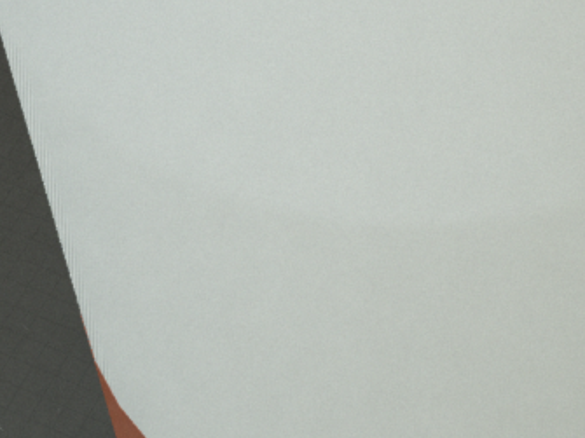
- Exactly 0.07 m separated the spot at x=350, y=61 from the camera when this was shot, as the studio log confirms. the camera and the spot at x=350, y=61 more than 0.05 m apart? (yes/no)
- Yes.
